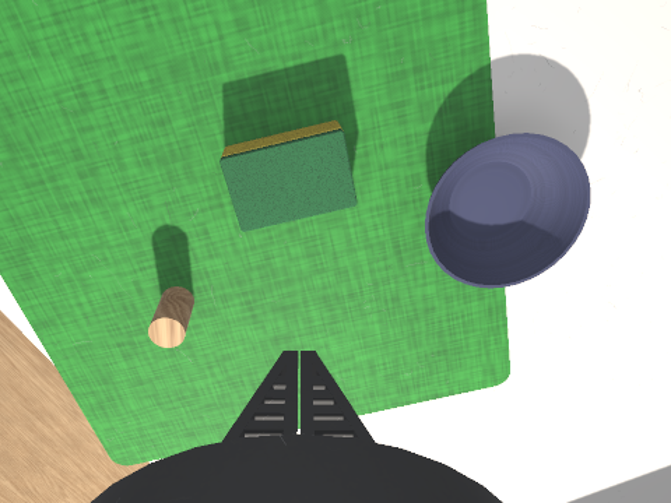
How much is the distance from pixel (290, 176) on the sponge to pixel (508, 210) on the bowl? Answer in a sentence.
Taking depth into account, pixel (290, 176) on the sponge and pixel (508, 210) on the bowl are 198 mm apart.
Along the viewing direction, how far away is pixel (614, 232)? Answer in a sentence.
Pixel (614, 232) is at a depth of 463 mm.
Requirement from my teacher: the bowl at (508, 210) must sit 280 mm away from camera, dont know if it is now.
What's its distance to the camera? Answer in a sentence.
The bowl at (508, 210) sits 435 mm from the camera.
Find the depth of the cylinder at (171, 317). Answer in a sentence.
The cylinder at (171, 317) has a depth from the camera of 393 mm.
